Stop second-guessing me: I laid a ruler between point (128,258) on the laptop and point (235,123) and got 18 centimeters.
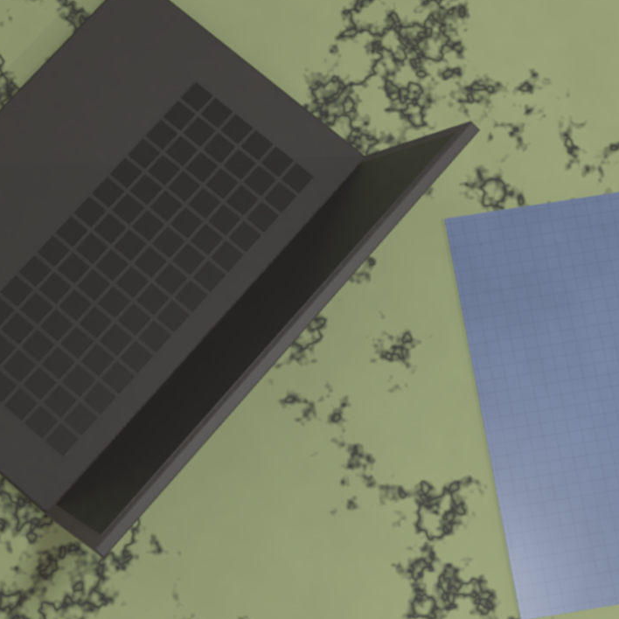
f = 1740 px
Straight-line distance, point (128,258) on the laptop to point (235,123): 18 centimeters.
